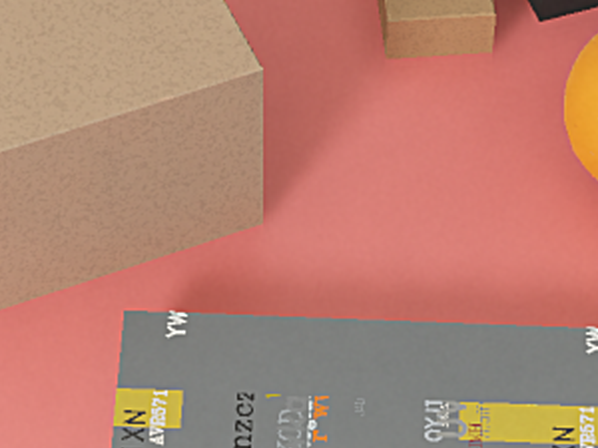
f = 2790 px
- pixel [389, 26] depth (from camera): 112 centimetres
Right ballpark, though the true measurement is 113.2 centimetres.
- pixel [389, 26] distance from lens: 113.2 centimetres
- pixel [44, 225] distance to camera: 103.8 centimetres
